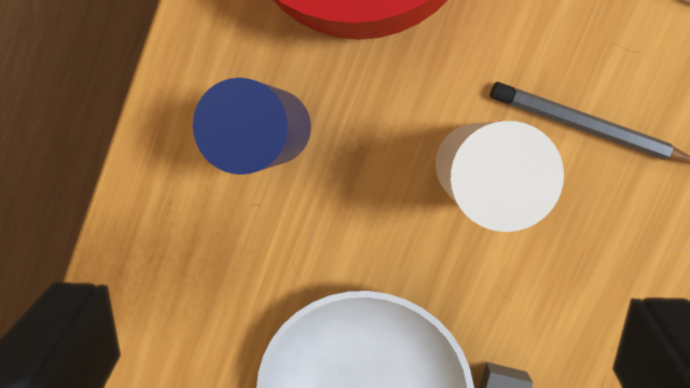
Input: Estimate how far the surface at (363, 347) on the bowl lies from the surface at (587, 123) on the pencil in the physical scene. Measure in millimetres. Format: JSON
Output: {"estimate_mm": 149}
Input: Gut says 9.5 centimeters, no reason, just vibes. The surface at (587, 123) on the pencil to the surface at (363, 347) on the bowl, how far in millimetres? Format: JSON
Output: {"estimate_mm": 149}
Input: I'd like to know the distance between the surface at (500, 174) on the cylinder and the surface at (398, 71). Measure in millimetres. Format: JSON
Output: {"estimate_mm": 97}
